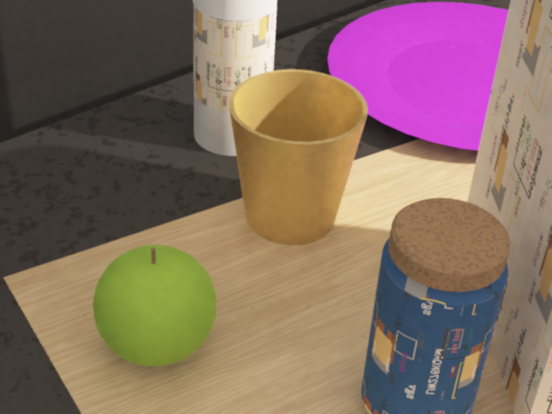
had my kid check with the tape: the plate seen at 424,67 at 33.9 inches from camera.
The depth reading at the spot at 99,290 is 21.8 inches.
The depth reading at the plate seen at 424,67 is 33.9 inches.
